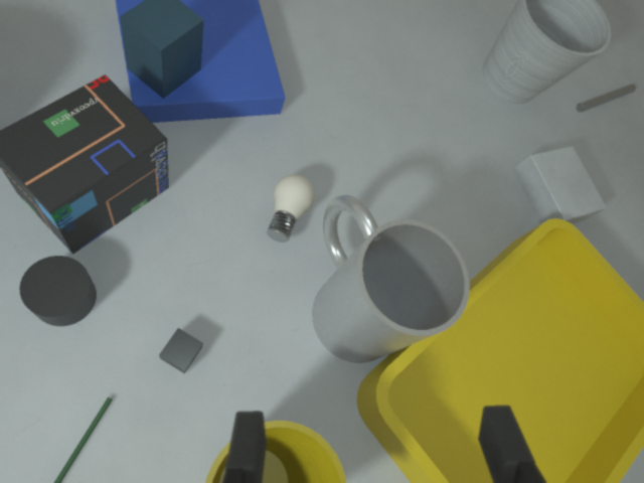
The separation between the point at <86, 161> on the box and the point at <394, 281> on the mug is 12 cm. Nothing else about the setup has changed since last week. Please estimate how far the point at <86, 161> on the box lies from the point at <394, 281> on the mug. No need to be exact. 12 cm
